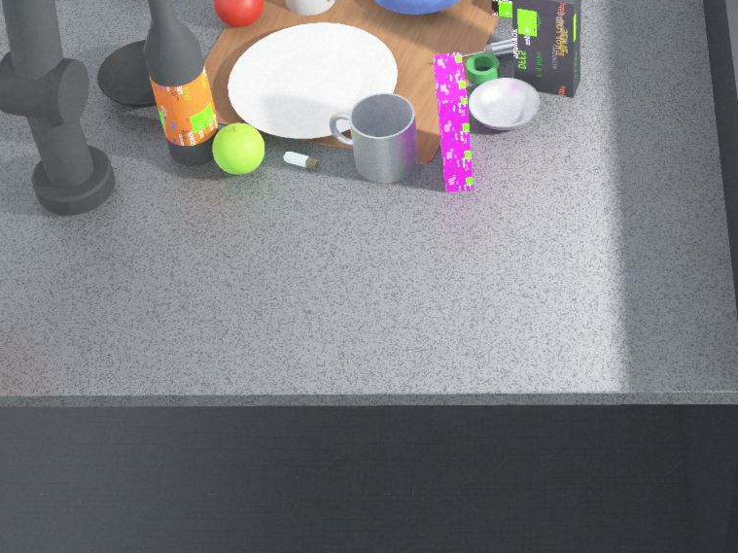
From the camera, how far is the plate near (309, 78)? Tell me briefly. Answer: About 2.32 metres from the camera.
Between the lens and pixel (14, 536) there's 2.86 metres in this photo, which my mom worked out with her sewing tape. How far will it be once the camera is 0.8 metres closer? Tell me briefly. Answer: That comes to 2.06 metres.
